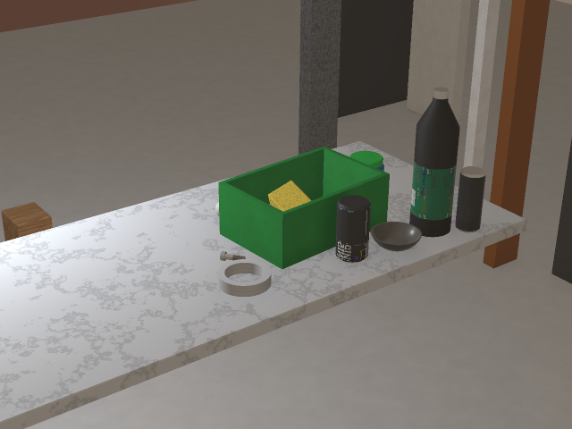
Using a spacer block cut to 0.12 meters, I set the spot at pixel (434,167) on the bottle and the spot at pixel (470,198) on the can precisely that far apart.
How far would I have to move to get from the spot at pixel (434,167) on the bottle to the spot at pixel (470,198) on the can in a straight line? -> Straight-line distance, the spot at pixel (434,167) on the bottle to the spot at pixel (470,198) on the can: 0.12 meters.
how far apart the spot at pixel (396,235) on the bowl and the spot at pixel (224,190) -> Going straight from the spot at pixel (396,235) on the bowl to the spot at pixel (224,190) covers 0.39 meters.
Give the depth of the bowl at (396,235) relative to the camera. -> Along the camera's viewing axis, the bowl at (396,235) is 2.12 meters out.
